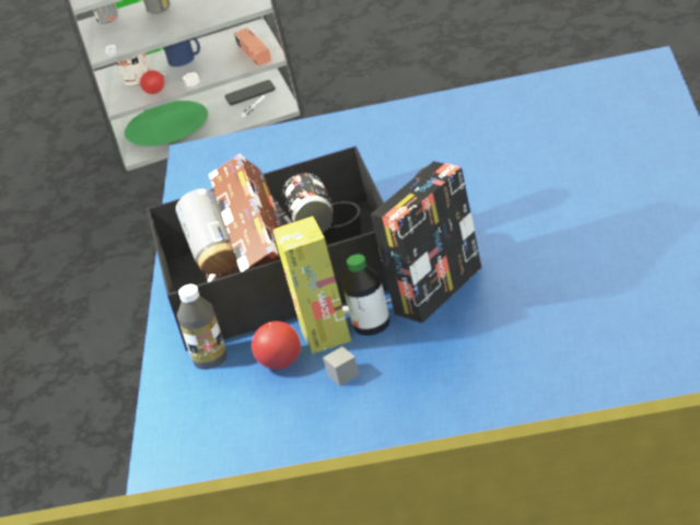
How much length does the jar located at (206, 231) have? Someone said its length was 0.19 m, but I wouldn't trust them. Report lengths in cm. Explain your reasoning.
Distance ≈ 281.9 cm
Edges: (192, 191), (219, 272)
Size in the image = sqrt((219 - 192)^2 + (272 - 191)^2) = 85 px
Focal length ≈ 1630 px
Real size = distance * size in the image / focal length = 281.9 * 85 / 1630 = 14.7 cm
